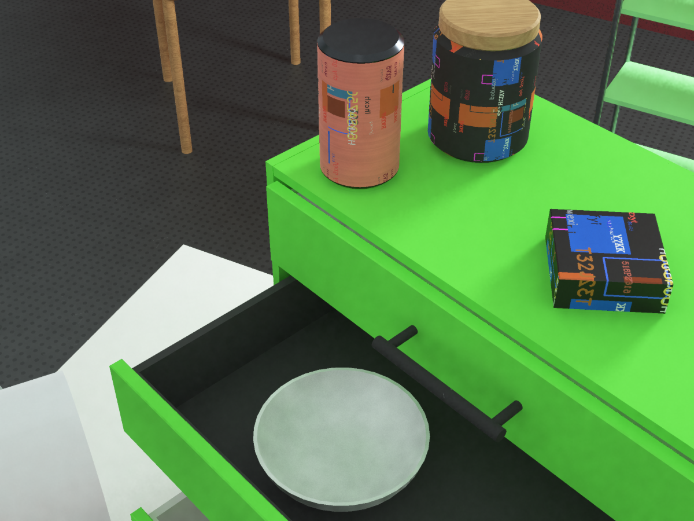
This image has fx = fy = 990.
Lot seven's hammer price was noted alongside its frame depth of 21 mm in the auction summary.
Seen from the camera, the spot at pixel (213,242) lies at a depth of 2322 mm.
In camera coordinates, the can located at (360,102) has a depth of 749 mm.
